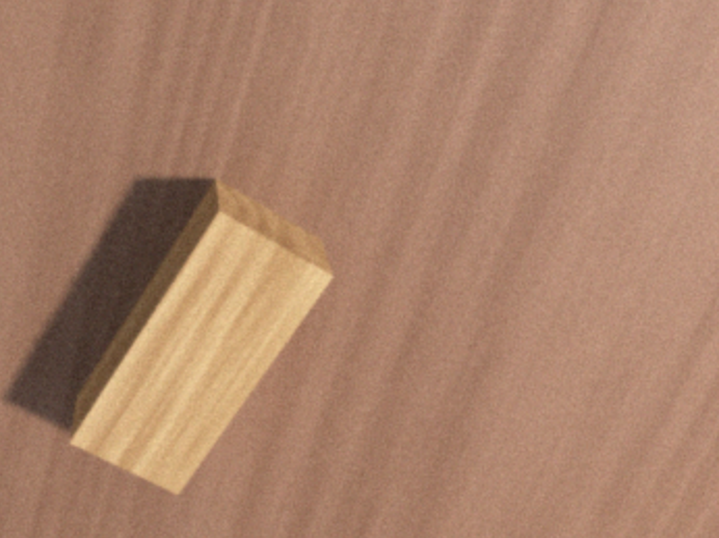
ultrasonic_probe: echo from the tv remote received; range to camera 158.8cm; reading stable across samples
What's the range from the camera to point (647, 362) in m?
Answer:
0.241 metres
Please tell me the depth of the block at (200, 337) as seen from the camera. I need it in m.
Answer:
0.202 metres
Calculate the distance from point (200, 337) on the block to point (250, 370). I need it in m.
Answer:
0.012 metres
